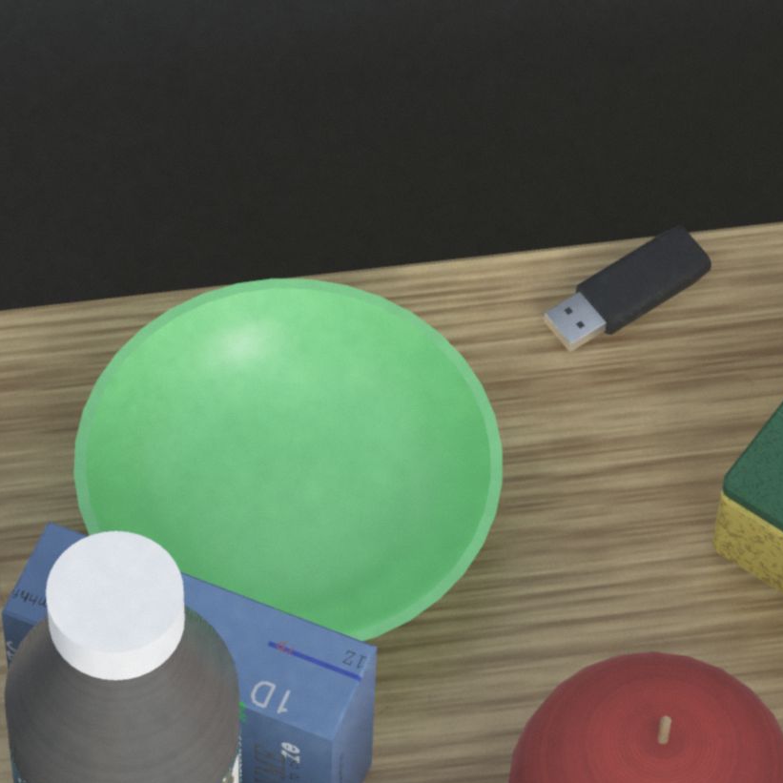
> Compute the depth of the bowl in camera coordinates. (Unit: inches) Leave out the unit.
46.6
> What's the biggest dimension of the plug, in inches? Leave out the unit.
1.9
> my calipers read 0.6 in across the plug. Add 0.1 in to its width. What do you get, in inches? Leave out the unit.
0.7
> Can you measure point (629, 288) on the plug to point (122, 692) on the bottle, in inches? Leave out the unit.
9.8
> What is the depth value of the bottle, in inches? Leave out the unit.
36.4
